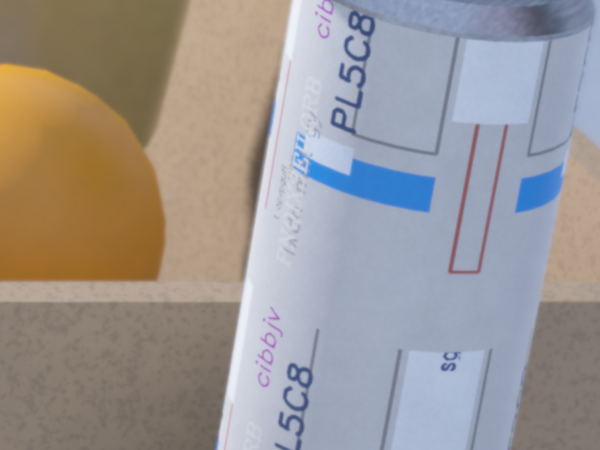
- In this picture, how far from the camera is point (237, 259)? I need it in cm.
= 111.4
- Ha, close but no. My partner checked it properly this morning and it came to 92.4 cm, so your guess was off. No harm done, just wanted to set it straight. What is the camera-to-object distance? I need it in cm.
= 92.4
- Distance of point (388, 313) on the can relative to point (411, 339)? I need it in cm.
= 0.5
